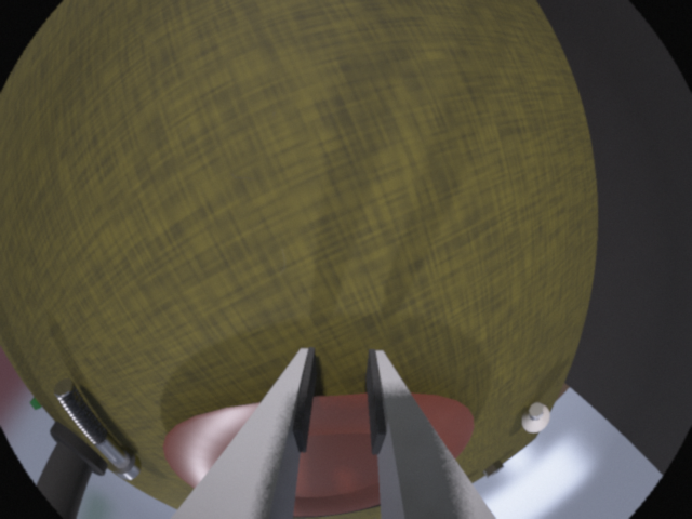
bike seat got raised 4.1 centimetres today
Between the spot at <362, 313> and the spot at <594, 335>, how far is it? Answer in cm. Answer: 49.4
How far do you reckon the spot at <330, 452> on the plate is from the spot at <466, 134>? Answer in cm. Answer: 18.6
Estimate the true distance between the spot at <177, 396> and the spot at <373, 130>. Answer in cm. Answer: 15.2
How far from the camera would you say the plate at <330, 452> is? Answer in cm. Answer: 11.6
